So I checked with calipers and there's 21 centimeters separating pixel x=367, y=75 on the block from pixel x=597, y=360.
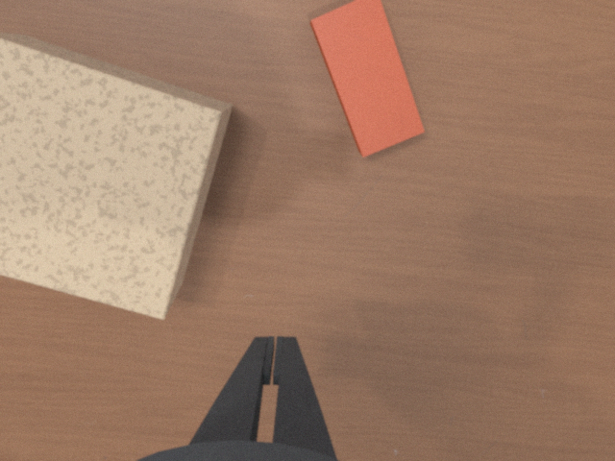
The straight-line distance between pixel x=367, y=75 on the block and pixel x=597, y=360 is 21 centimeters.
